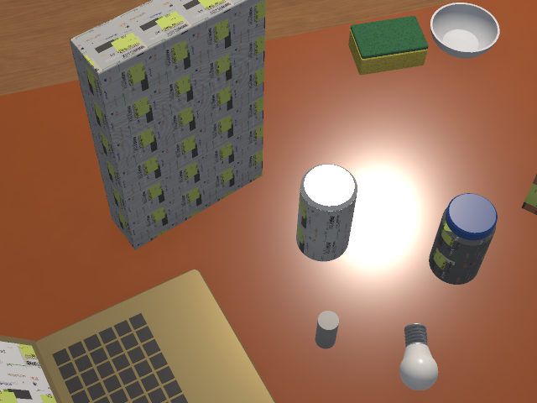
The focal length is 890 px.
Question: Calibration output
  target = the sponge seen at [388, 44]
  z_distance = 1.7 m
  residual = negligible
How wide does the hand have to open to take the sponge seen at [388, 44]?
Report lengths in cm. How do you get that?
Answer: Depth = 170.0 cm, as given
Opposite edges: (384, 20), (392, 70)
Apparent size = √((392 − 384)² + (70 − 20)²) = 51 px
Real size = depth × apparent size / focal length = 170.0 × 51 / 890 = 9.7 cm
